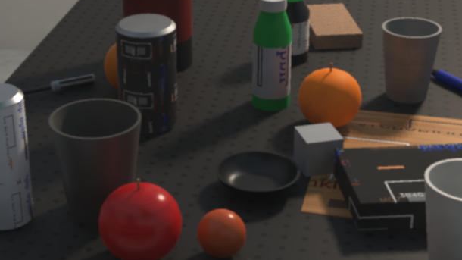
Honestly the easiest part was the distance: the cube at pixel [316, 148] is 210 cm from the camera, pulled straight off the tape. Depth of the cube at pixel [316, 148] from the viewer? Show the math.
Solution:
Depth ≈ 210.0 cm, as given
No estimate is needed, so the answer is 210.0 cm.
